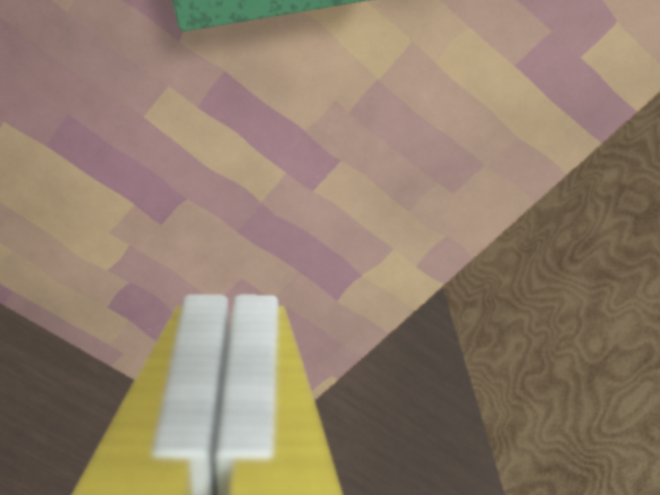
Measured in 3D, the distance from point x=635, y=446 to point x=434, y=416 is 72.8 cm.
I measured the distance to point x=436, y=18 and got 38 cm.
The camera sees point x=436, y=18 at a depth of 38 cm.
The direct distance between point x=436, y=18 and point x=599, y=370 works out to 49 cm.
